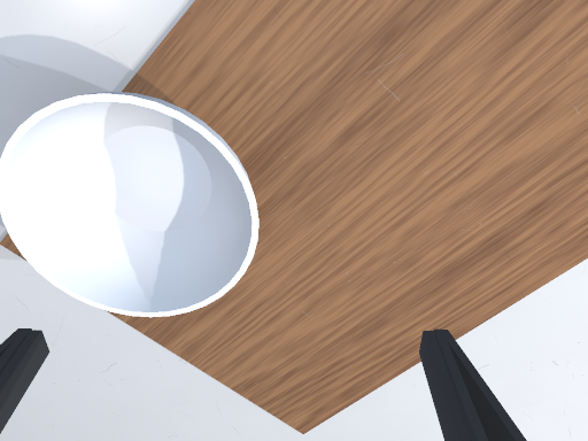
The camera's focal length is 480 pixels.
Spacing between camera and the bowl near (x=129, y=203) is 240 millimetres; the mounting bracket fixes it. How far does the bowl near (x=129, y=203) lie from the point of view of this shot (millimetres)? 240 millimetres.
